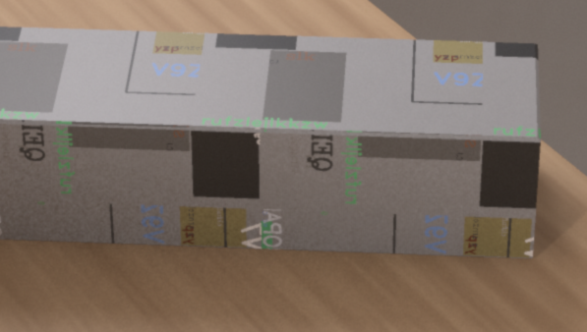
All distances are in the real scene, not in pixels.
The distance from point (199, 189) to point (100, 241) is 3 centimetres.
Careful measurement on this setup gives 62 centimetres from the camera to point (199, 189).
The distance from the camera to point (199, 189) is 62 centimetres.
